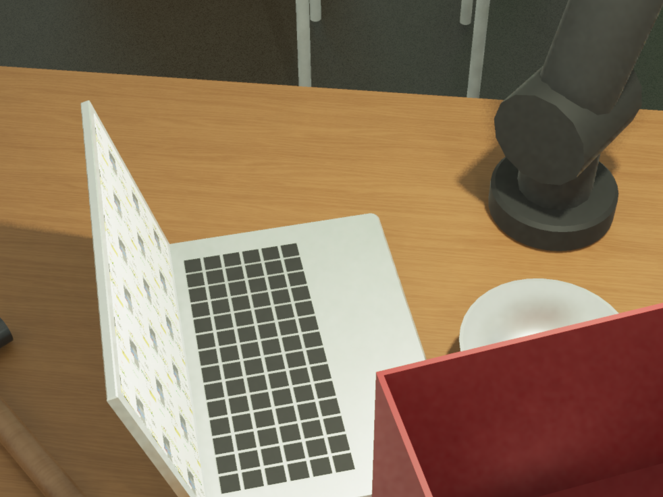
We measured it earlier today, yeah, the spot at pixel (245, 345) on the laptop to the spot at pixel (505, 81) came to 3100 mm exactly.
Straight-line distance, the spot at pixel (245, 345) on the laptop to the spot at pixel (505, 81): 3100 mm.
